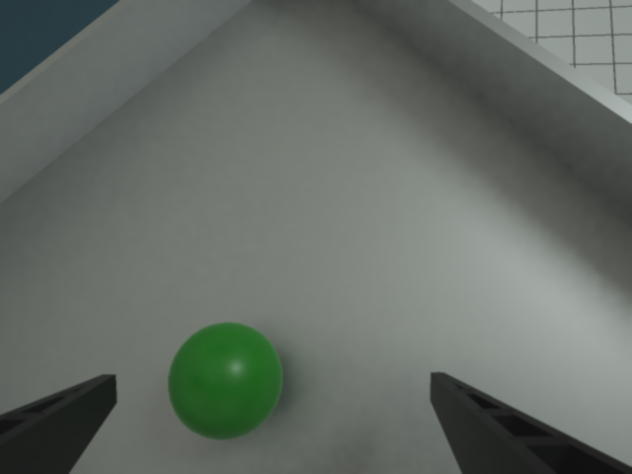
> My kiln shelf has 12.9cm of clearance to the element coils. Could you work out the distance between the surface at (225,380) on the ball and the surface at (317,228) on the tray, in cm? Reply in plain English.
Roughly 7.7cm in a straight line.
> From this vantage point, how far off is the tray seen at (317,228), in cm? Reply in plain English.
19.5cm, roughly.
